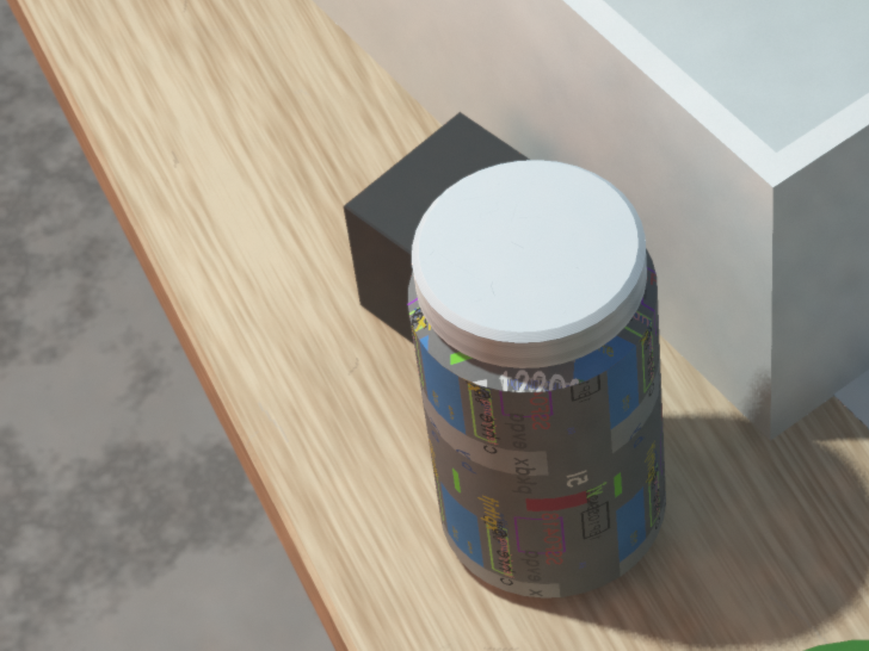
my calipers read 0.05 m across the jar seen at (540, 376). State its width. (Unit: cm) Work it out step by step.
True size = 5.0 cm (as stated)
So the width is 5.0 cm.
